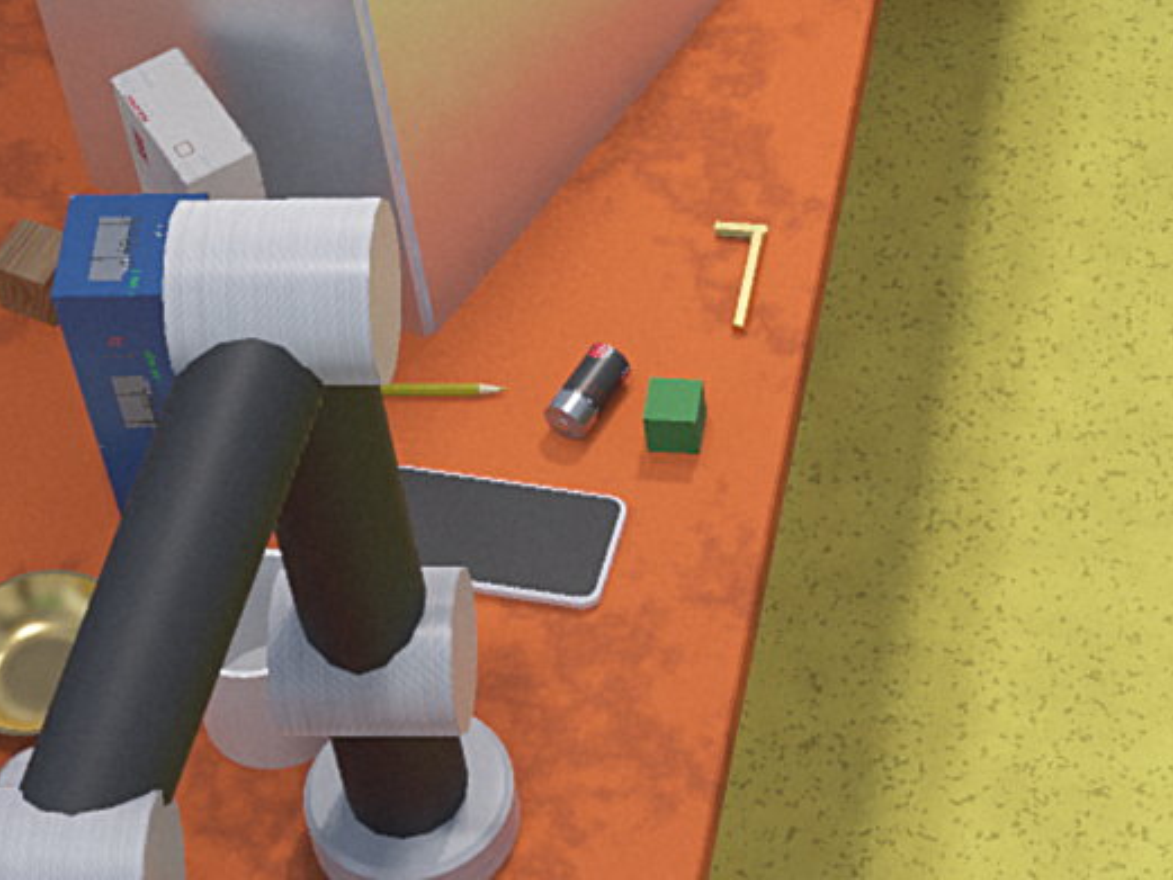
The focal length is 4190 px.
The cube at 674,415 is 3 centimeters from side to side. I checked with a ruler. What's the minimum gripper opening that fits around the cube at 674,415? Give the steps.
Physical size = 3.0 cm (given)
Answer: 3.0 cm
